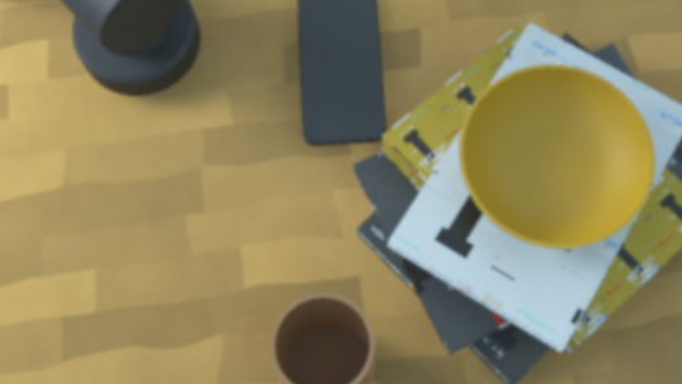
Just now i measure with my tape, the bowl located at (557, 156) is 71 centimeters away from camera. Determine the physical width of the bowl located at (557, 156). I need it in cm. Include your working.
Depth = 71.0 cm, as given
Endpoints: (459, 156), (653, 156)
Size in pixels = 653 - 459 = 194 px
Focal length ≈ 1010 px
Real size = depth * size in pixels / focal length = 71.0 * 194 / 1010 = 13.6 cm
